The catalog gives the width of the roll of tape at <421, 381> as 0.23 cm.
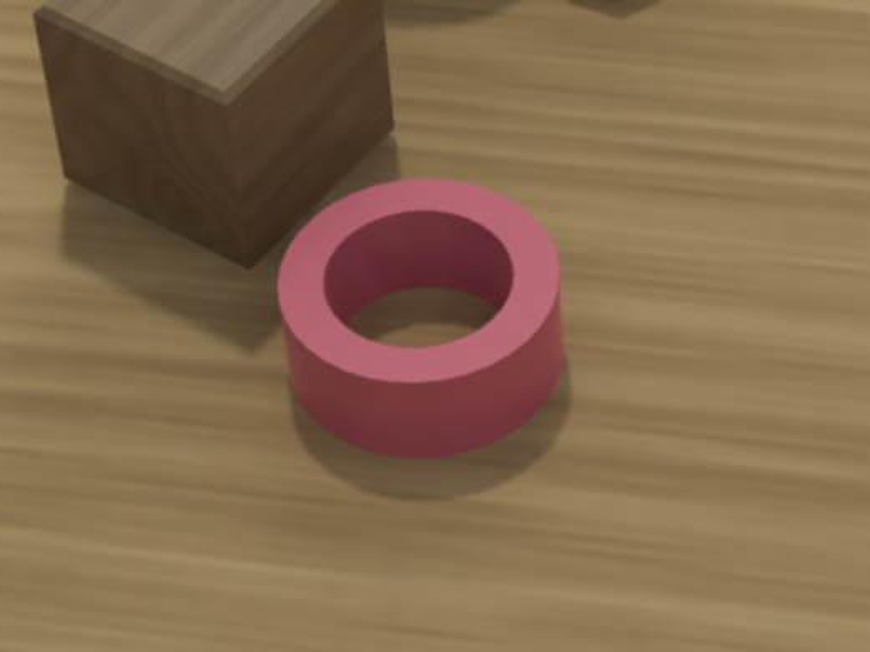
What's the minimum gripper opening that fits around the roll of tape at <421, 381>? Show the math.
0.23 cm can't be right, so I'll go by the picture.
Depth: about 61.4 cm
Edges: (283, 326), (560, 311)
Apparent size = sqrt((560 - 283)^2 + (326 - 311)^2) = 277 px
Focal length: about 3700 px
Physical size = depth * apparent size / focal length = 61.4 * 277 / 3700 = 4.6 cm
